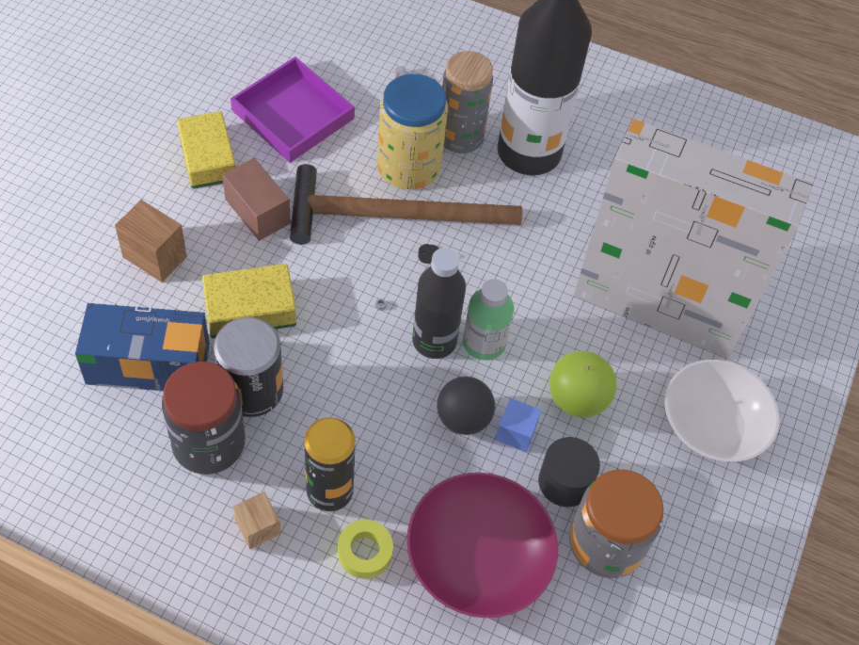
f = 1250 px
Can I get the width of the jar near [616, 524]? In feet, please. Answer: 0.3
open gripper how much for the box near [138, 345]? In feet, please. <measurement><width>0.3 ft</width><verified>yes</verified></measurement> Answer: 0.3
